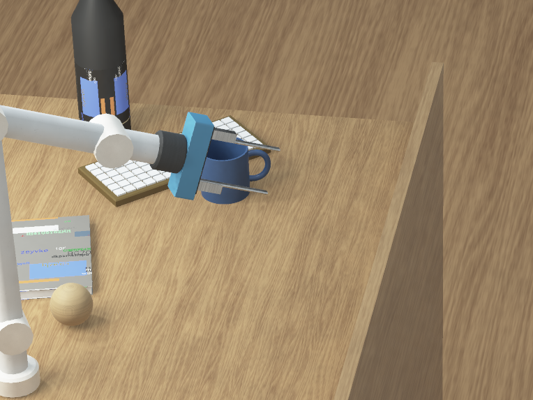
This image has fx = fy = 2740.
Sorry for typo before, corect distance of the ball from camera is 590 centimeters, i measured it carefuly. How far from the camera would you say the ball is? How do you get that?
Distance from the camera: about 590.0 cm (as stated)
So the depth is 590.0 cm.
